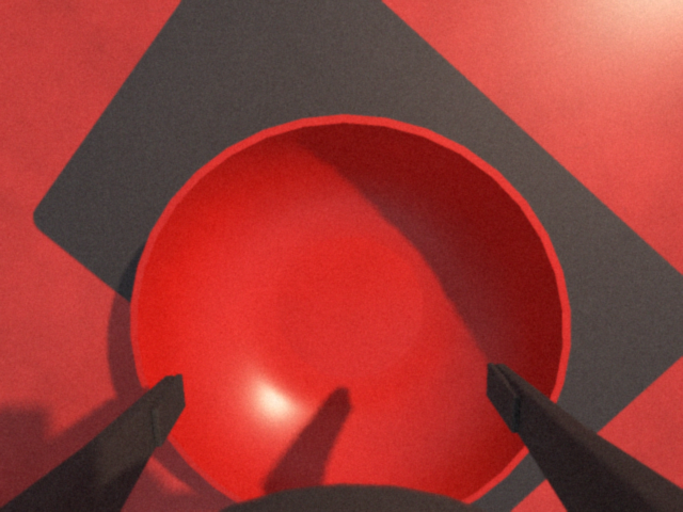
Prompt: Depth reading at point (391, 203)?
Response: 22.1 centimeters

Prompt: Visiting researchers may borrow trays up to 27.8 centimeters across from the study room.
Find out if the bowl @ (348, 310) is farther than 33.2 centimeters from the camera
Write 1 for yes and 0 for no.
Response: 0

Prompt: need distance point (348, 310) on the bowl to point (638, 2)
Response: 19.9 centimeters

